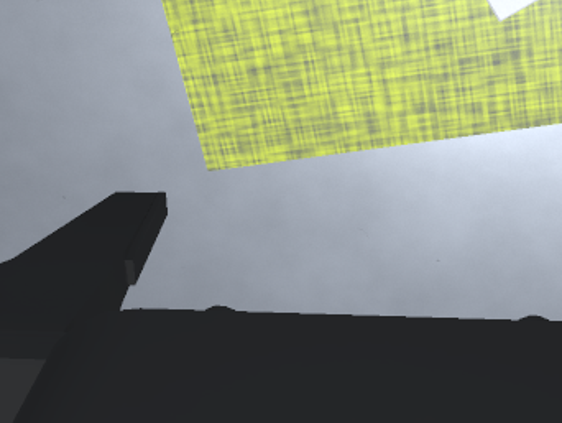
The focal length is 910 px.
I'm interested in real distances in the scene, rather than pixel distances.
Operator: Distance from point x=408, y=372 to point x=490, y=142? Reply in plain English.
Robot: Around 0.336m, point to point.
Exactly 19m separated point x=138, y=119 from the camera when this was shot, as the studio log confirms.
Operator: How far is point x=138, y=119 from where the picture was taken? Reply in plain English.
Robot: It looks closer to 0.427m, so I'd double-check that 19m.
